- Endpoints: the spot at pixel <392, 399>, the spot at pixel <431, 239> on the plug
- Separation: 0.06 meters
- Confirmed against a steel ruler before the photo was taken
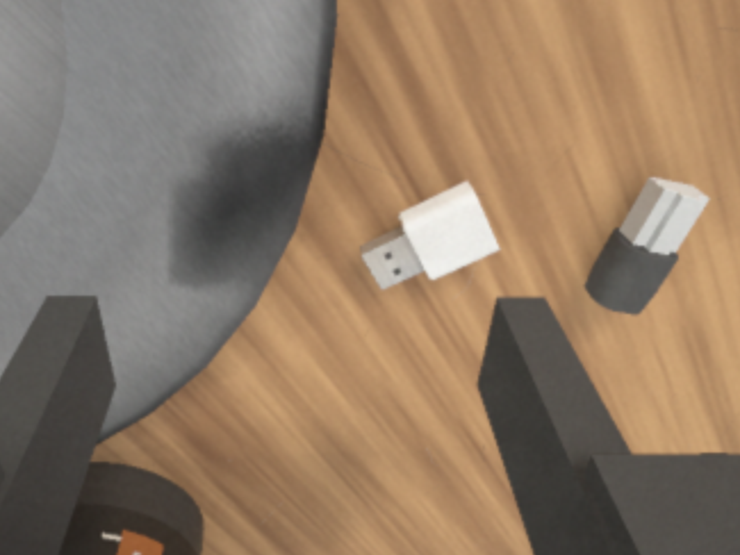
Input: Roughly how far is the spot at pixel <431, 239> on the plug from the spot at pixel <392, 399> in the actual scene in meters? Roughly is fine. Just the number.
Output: 0.06
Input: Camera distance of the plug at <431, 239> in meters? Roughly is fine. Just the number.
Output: 0.14
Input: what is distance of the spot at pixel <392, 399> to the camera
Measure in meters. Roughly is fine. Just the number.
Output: 0.18
